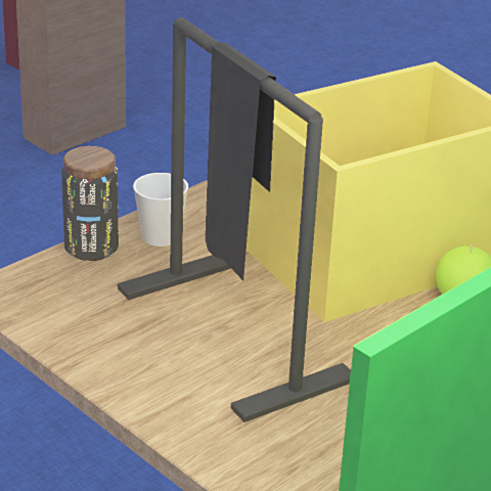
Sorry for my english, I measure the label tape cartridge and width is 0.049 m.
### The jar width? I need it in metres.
0.07 metres.

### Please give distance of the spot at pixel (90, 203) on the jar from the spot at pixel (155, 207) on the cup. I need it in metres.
0.1 metres.

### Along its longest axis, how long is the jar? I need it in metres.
0.15 metres.

